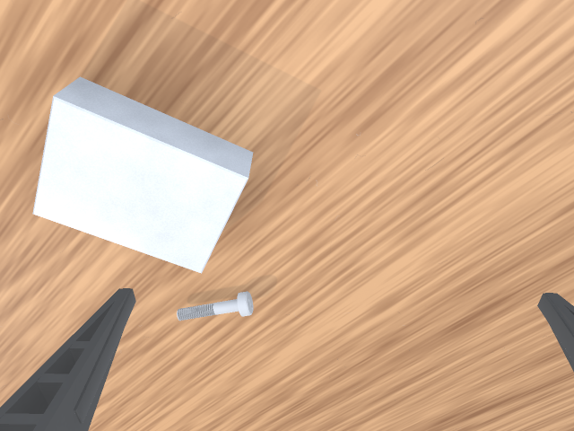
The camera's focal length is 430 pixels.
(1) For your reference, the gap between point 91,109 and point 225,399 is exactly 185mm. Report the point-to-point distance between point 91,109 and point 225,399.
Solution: 185mm
